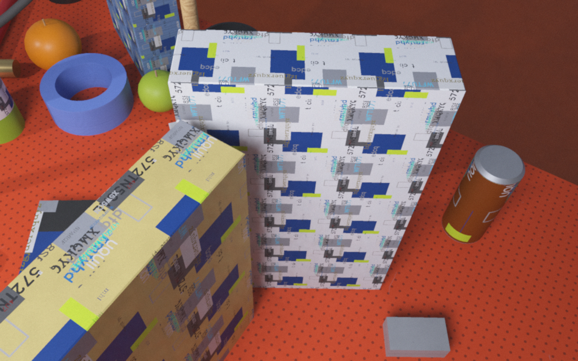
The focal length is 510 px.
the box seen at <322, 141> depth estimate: 38 cm
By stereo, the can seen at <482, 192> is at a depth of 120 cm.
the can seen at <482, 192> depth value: 120 cm
